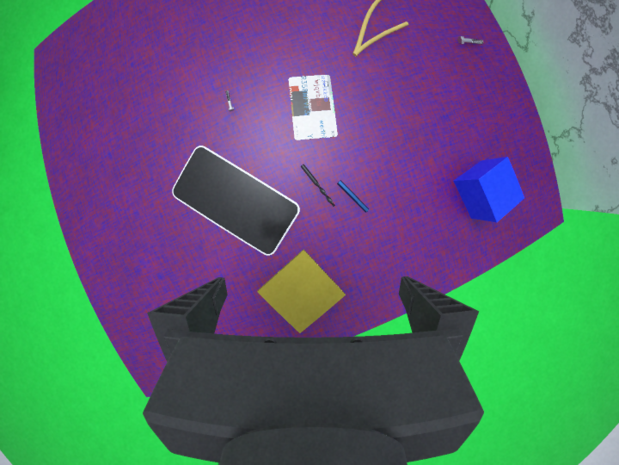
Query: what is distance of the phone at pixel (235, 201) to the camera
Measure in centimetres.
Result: 33.9 cm
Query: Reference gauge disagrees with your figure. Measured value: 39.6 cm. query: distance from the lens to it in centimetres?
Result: 39.6 cm
